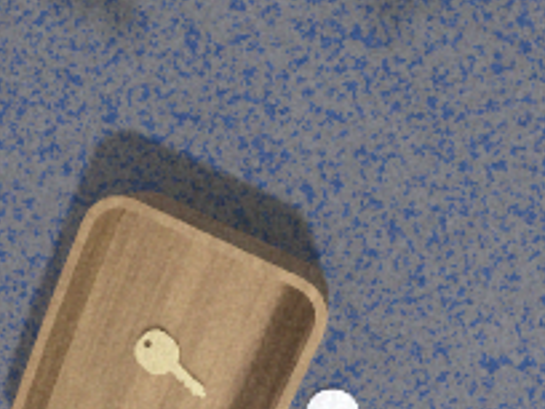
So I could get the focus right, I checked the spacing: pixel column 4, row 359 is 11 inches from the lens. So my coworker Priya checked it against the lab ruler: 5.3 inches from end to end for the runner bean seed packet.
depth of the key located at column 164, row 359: 11 inches
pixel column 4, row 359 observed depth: 11 inches
